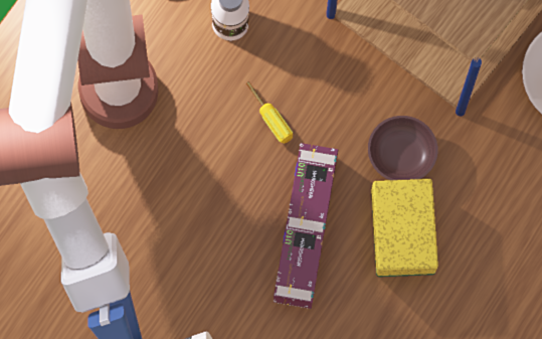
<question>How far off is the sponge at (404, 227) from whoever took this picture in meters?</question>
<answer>2.68 metres.</answer>
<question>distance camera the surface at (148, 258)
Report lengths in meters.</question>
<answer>2.71 metres.</answer>
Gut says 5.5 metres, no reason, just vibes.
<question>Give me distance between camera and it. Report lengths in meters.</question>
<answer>2.71 metres.</answer>
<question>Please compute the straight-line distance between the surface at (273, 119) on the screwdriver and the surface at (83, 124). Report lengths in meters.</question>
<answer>0.23 metres.</answer>
